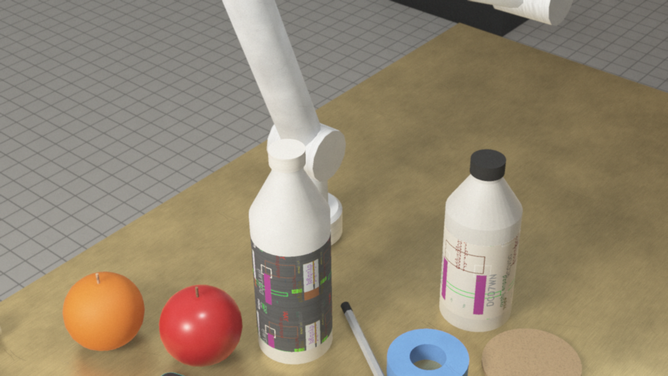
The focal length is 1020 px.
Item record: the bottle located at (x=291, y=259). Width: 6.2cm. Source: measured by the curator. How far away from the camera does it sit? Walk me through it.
True span ≈ 6.2 cm (from the question)
Endpoints: (251, 252), (331, 250)
Span in pixels = √((331 - 251)² + (252 - 250)²) = 80 px
Distance = focal length × true span / span in pixels = 1020 × 6.2 / 80 = 79.0 cm
